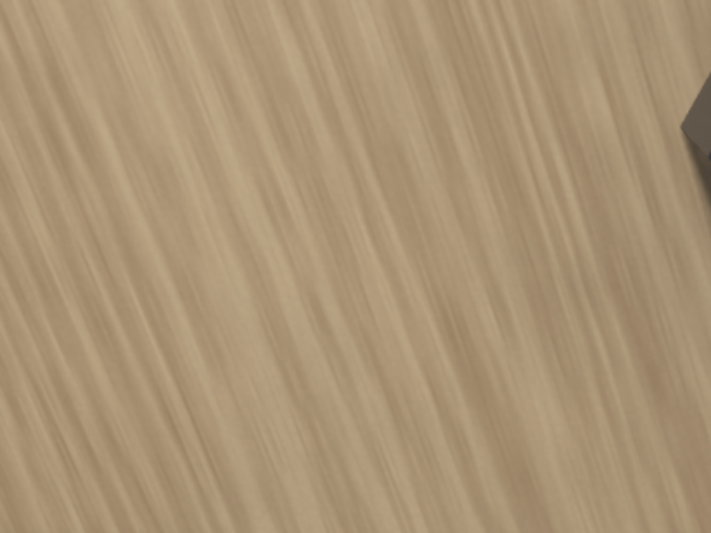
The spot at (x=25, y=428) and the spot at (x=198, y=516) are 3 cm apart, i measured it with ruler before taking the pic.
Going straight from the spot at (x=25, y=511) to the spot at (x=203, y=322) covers 4 cm.
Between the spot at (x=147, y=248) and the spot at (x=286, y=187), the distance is 2 cm.
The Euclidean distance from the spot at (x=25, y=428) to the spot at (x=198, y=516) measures 3 cm.
